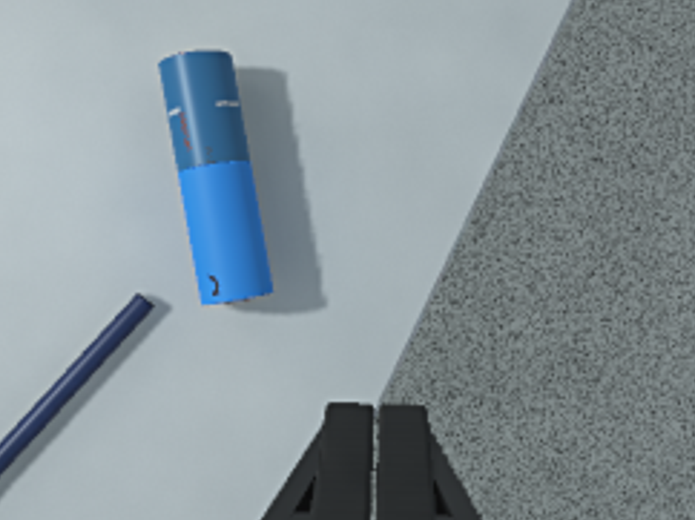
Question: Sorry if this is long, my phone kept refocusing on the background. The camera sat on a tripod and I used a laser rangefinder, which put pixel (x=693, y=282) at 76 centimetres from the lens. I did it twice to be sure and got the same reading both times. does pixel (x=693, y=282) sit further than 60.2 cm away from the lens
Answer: Yep.

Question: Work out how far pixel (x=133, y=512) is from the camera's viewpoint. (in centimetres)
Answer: 19.4 cm.

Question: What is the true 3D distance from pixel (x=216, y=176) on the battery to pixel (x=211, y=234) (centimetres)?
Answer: 1.3 cm.

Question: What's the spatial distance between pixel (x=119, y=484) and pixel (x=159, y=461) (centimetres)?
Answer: 1 cm.

